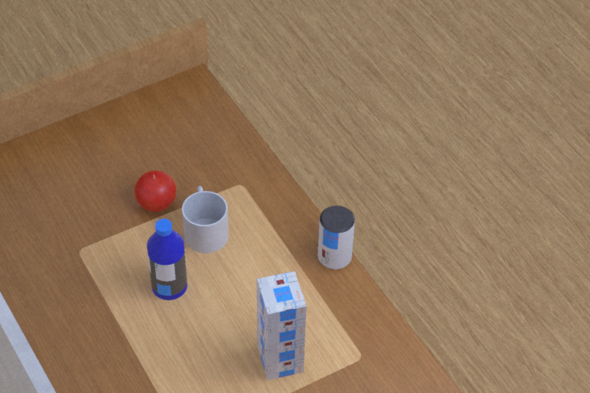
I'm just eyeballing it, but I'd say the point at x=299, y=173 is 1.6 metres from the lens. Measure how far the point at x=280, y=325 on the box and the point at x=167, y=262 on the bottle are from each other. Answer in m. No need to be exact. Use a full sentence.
In the real scene, the point at x=280, y=325 on the box and the point at x=167, y=262 on the bottle are separated by 0.3 metres, point to point.

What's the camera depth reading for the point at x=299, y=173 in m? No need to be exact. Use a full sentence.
The point at x=299, y=173 has a depth from the camera of 3.5 metres.

